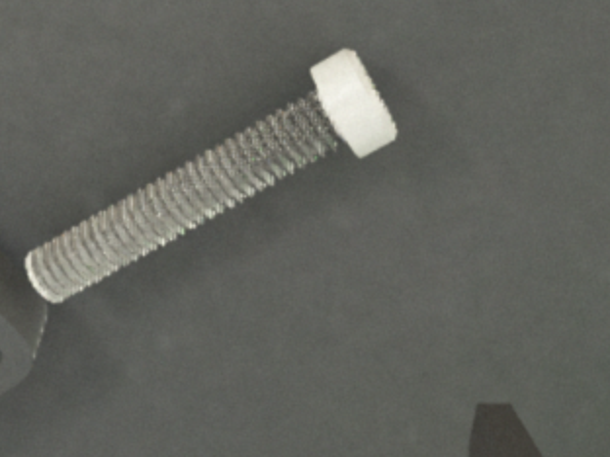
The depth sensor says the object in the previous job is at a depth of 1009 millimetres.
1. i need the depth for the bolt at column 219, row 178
about 210 millimetres
